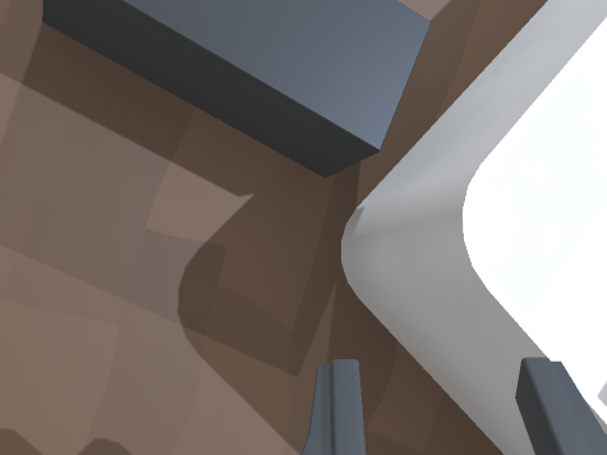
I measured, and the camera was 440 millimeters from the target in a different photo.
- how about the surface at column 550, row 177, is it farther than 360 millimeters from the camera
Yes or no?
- No.
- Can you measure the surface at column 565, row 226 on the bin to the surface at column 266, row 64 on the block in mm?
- 159 millimeters.
